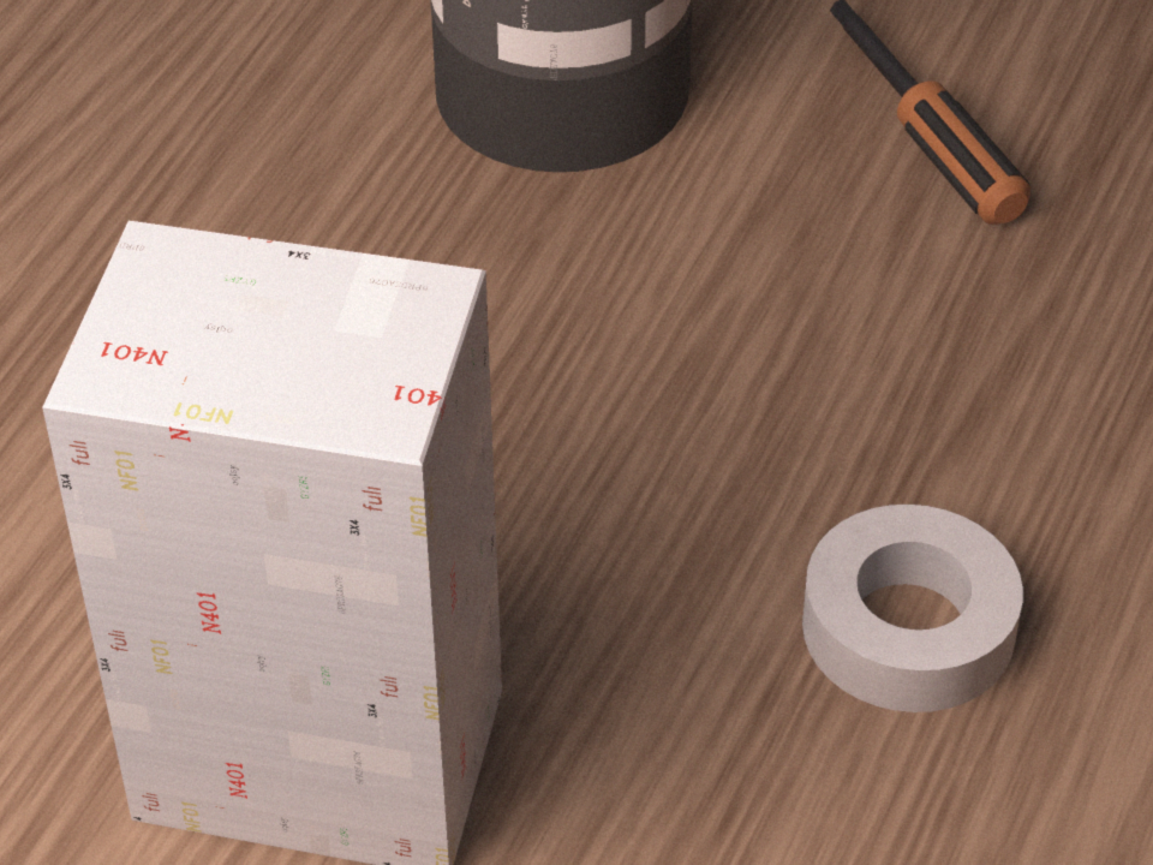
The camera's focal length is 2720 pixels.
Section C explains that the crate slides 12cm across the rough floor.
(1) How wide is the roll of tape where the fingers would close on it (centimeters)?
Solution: Around 5.9 centimeters, I'd say.
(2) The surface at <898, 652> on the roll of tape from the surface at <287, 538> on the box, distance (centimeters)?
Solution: Close to 20 centimeters.
